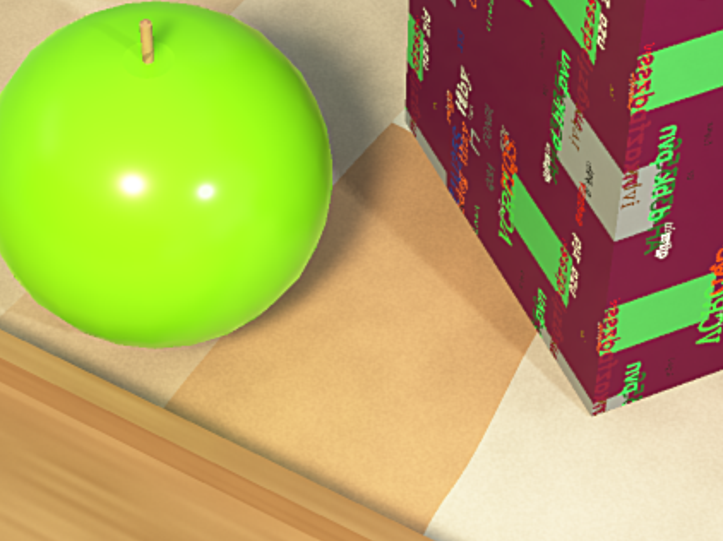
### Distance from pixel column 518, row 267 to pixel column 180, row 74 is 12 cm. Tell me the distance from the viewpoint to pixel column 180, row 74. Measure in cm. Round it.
about 66 cm

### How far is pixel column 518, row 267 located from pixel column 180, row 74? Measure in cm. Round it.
12 cm

